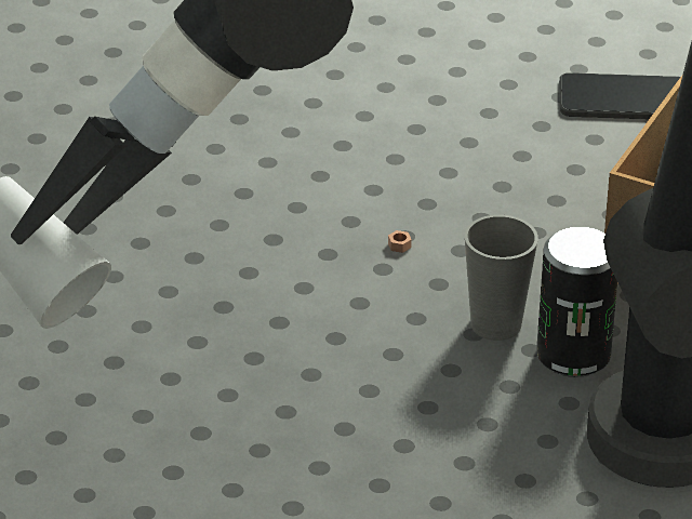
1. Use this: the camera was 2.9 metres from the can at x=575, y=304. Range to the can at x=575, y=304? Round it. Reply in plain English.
That's given as 2.9 metres.
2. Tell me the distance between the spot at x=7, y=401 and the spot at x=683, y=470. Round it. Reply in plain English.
Straight line: 0.7 metres.
